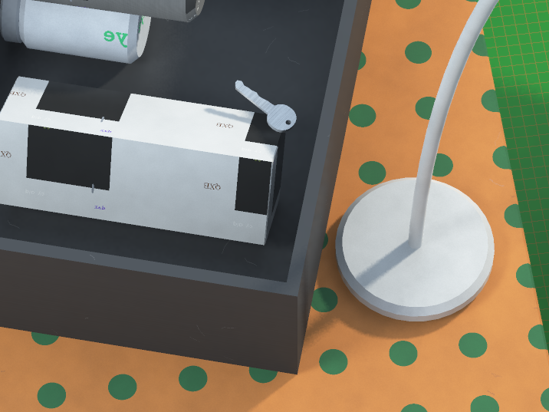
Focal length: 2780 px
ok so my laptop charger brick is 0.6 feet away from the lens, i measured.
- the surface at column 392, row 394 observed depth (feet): 6.6
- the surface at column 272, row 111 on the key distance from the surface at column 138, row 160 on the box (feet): 0.3
